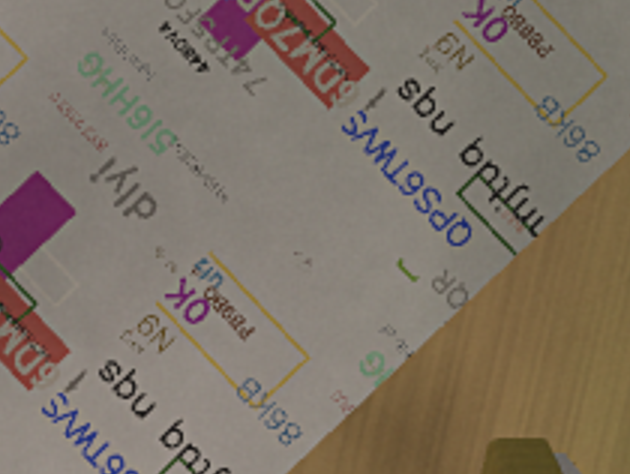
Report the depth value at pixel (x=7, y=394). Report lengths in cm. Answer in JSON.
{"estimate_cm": 12.2}

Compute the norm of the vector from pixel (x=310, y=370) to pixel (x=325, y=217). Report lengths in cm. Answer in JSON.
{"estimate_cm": 2.1}

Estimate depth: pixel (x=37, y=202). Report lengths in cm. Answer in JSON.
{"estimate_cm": 12.2}

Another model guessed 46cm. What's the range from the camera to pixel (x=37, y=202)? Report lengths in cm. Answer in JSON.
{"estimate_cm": 12.2}

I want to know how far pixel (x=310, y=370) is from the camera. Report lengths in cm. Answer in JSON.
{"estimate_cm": 12.7}

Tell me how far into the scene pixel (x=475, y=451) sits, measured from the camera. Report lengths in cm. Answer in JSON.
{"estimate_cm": 13.1}

